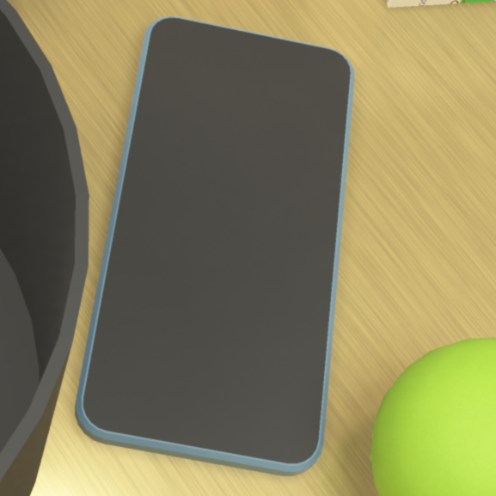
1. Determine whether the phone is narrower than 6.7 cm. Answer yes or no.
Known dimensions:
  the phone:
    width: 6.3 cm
yes
